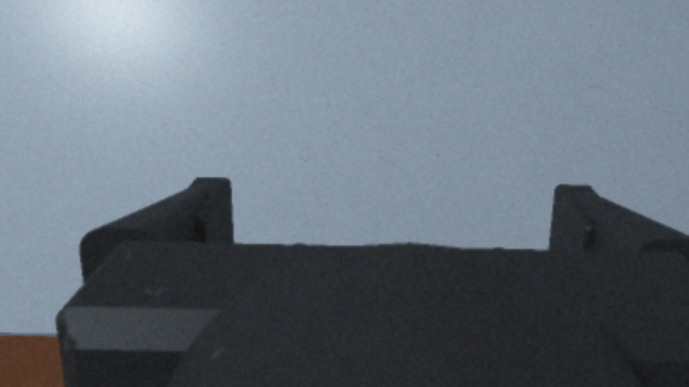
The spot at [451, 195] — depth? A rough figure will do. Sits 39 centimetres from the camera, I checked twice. Depth: 39 centimetres.
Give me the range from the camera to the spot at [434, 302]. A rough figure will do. Depth: 6 centimetres.
